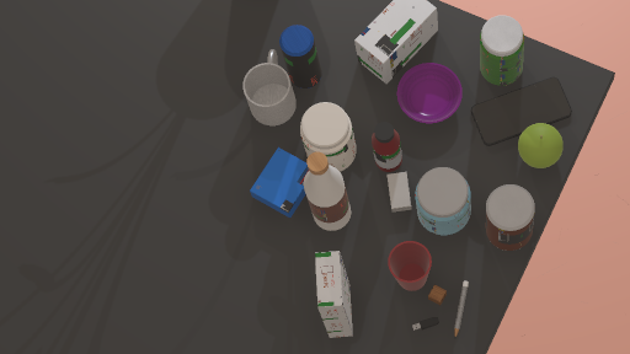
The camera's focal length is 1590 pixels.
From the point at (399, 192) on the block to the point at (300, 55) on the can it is 0.9 ft.
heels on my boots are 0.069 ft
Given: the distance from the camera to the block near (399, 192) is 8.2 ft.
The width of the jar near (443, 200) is 0.3 ft.
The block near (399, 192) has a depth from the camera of 8.2 ft.
